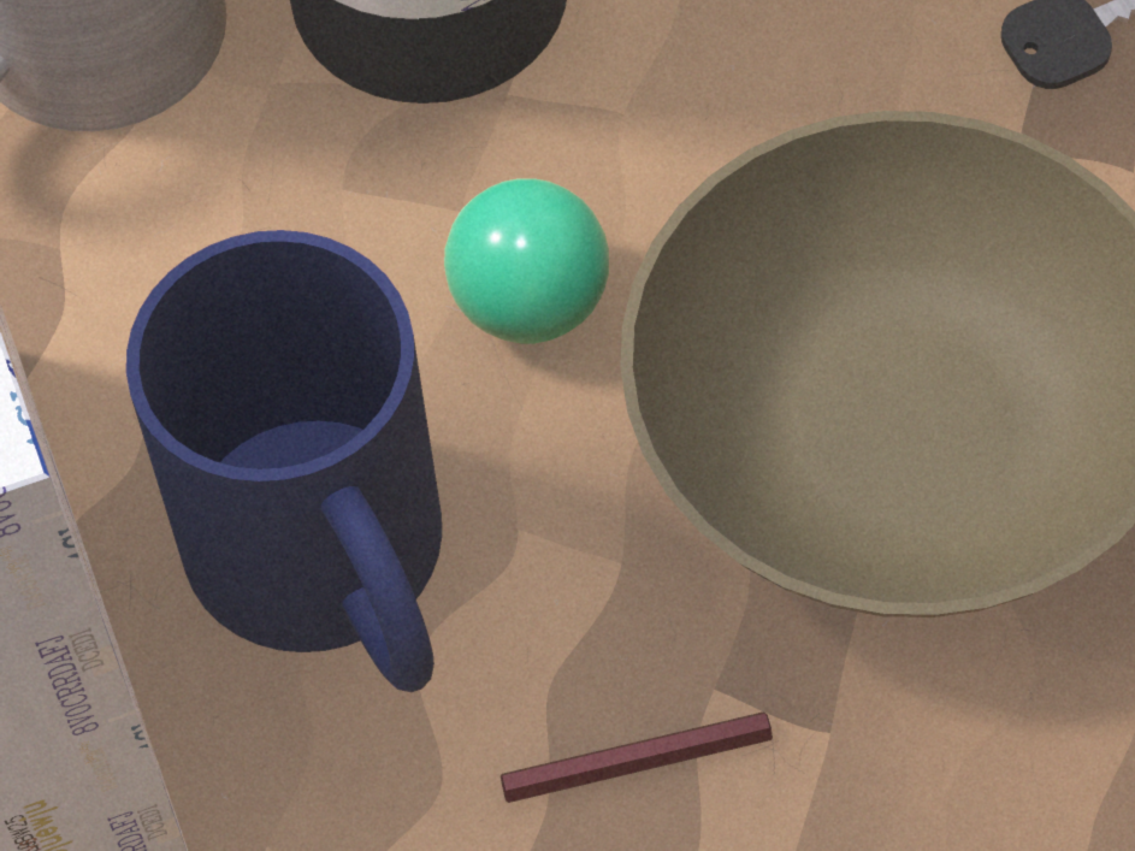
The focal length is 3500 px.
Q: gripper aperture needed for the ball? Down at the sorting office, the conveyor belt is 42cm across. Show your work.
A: Distance from the camera ≈ 88.0 cm
Endpoints: (444, 260), (608, 260)
Span in pixels = 608 − 444 = 164 px
Real span = distance from the camera × span in pixels / focal length = 88.0 × 164 / 3500 = 4.1 cm
